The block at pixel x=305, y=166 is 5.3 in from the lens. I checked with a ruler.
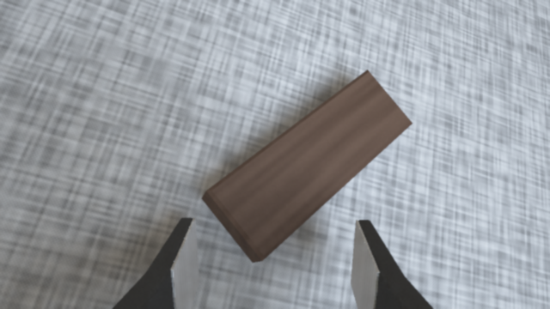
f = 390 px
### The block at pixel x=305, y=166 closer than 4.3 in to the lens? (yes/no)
no

